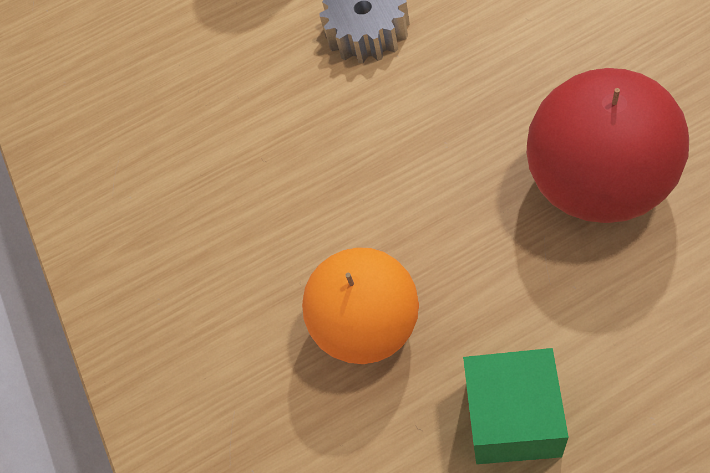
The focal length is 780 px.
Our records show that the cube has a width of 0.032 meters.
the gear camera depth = 0.387 meters
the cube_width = 0.032 meters
